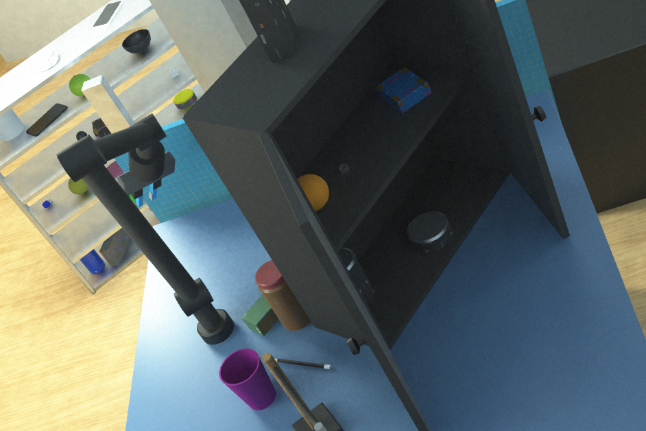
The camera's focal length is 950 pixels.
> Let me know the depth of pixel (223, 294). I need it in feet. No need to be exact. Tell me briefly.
About 7 feet from the camera.
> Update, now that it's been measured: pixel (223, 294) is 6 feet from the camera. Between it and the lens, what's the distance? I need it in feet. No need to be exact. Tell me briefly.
6 feet from the camera.
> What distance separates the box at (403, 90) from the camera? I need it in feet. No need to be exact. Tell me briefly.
The camera is 5 feet from the box at (403, 90).
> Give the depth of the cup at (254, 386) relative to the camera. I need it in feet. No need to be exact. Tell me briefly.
The camera is 5 feet from the cup at (254, 386).
